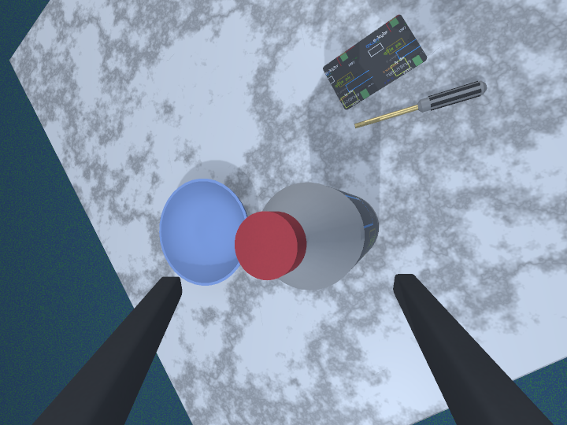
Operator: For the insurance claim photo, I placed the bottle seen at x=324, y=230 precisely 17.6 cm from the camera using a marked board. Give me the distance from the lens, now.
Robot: 17.6 cm
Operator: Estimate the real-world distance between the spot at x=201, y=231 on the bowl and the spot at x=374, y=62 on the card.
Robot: roughly 29.3 cm
